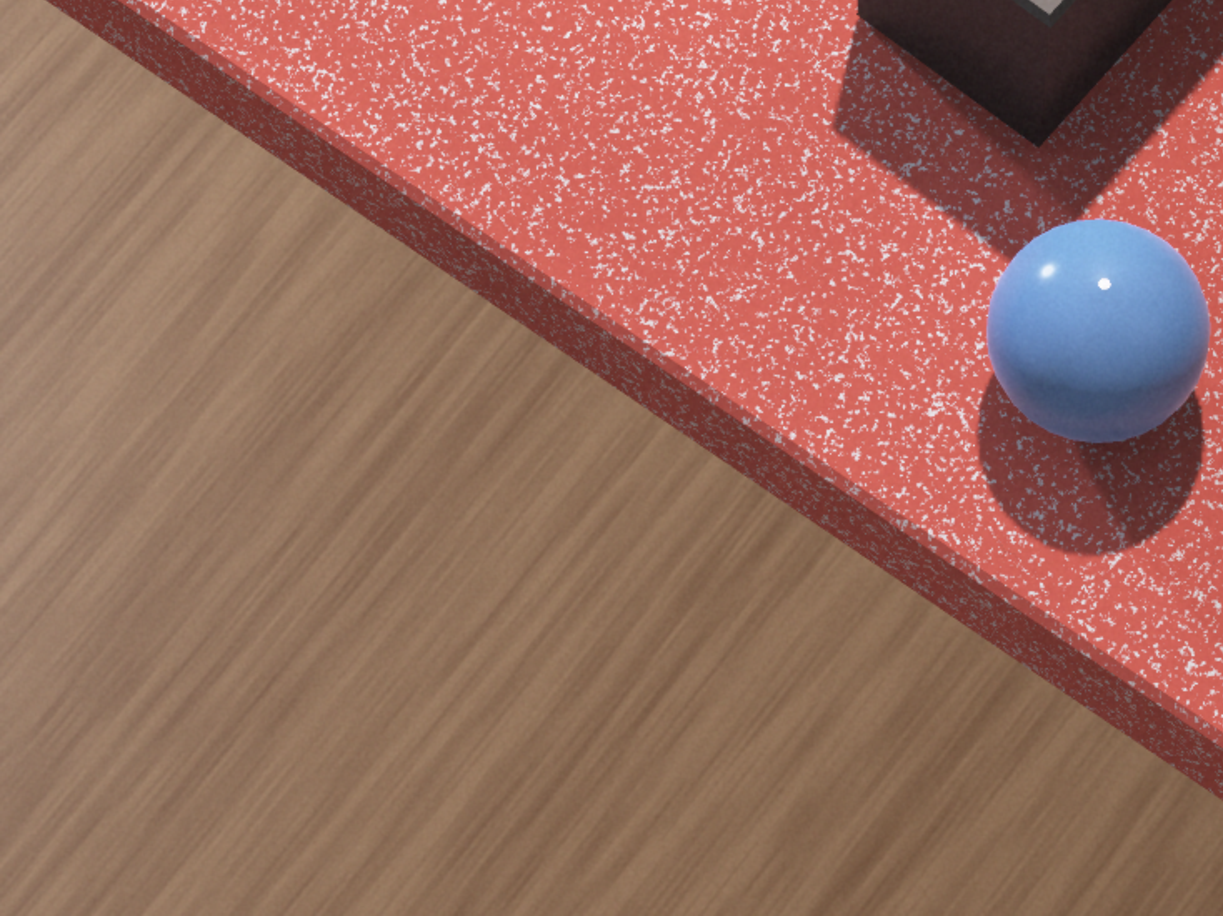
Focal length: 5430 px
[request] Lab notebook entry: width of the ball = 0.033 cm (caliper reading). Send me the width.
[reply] 0.033 cm can't be right. It looks like about 4.2 cm.
